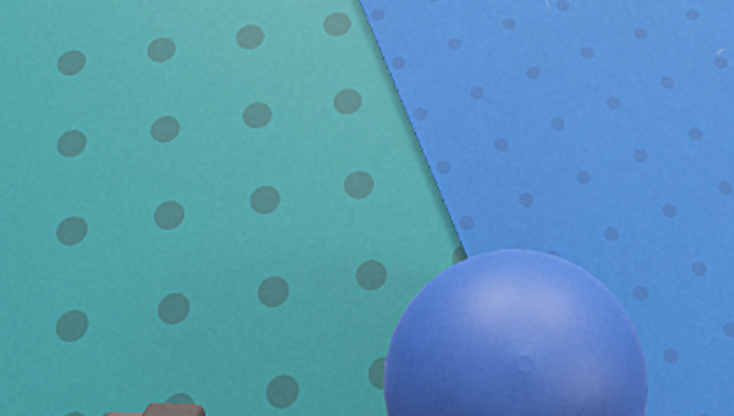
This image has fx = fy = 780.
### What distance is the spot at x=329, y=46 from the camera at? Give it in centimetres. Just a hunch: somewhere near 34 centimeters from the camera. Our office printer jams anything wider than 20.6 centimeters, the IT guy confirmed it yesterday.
In camera coordinates, the spot at x=329, y=46 has a depth of 23.5 cm.

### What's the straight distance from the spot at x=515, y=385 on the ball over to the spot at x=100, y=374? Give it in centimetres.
The distance from the spot at x=515, y=385 on the ball to the spot at x=100, y=374 is 11.7 cm.

